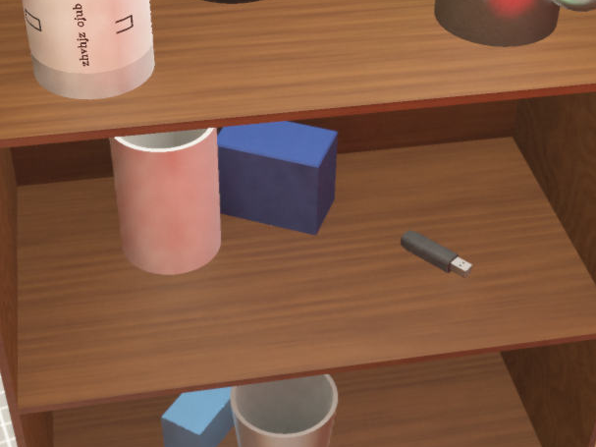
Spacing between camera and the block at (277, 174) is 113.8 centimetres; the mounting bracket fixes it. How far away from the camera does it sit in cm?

The camera is 113.8 centimetres from the block at (277, 174).

